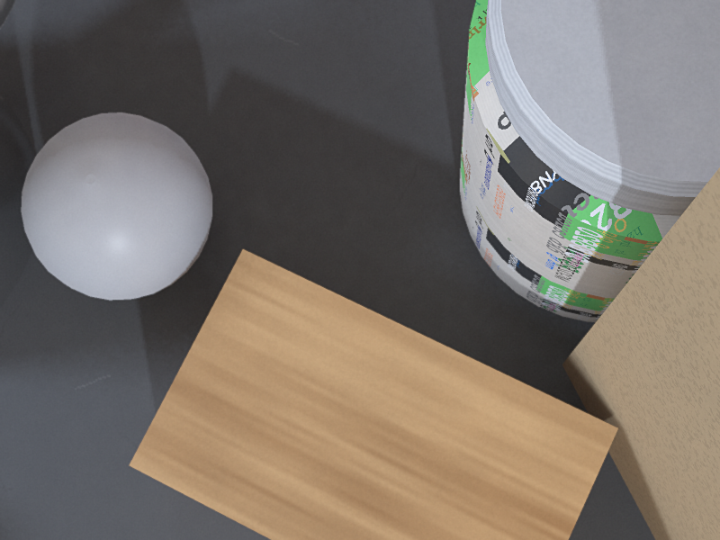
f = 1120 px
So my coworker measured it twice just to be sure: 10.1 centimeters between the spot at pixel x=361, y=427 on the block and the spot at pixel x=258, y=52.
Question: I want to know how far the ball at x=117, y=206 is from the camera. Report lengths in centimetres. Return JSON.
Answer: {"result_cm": 22.3}

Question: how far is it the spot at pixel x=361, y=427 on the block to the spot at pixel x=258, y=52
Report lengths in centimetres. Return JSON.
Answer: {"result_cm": 10.1}

